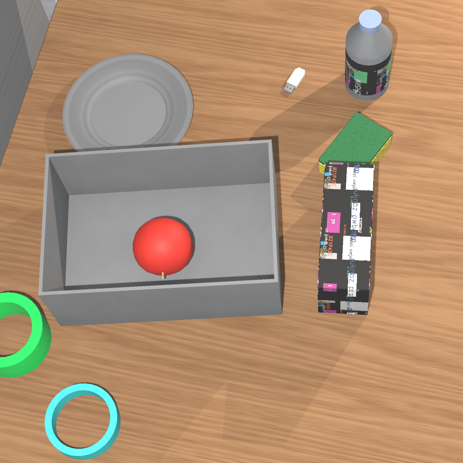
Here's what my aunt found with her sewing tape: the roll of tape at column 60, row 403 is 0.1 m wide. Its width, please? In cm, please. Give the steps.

True span: about 10.0 cm, as given
So the width is 10.0 cm.
